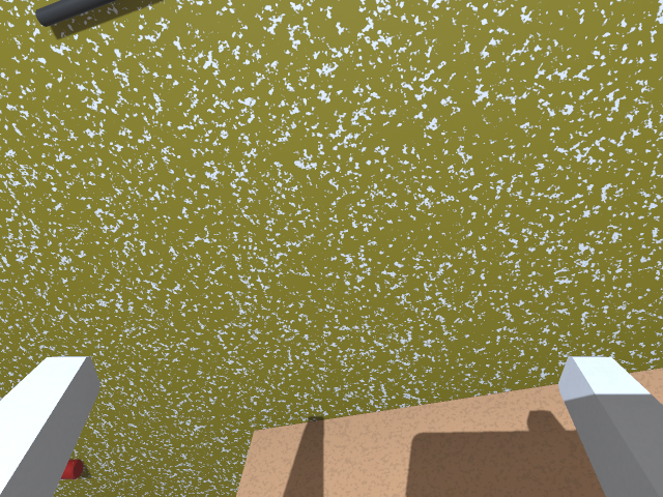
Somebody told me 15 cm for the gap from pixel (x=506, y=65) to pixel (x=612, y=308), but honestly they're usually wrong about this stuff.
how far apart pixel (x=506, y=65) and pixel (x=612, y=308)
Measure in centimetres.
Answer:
10.7 centimetres or so.
